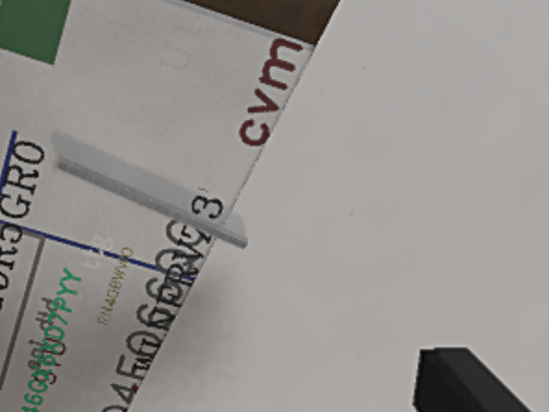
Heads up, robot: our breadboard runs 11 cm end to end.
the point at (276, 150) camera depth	16.7 cm
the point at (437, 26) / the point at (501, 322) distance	10.4 cm
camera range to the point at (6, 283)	16.5 cm
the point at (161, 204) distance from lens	16.2 cm
